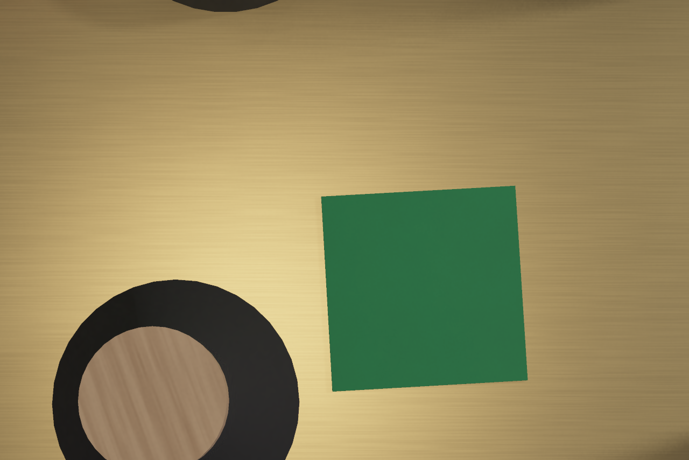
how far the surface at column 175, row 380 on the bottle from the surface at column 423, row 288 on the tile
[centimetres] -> 24cm
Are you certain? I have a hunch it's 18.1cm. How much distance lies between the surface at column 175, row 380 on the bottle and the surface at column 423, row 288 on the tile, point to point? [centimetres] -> 24cm
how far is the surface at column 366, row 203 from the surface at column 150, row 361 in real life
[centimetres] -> 24.1cm
